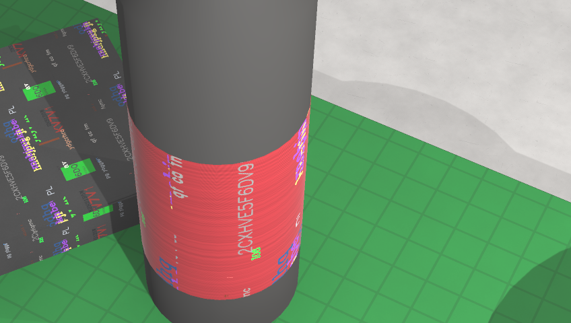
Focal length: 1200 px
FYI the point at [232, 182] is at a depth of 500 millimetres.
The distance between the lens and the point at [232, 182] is 500 millimetres.
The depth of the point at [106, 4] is 1902 millimetres.
